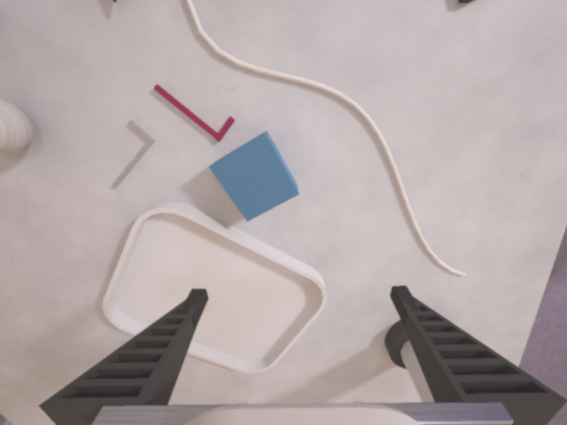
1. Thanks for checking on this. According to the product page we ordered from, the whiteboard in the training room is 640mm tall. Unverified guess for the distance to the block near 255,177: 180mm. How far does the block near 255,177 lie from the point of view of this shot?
Estimated at 209mm.
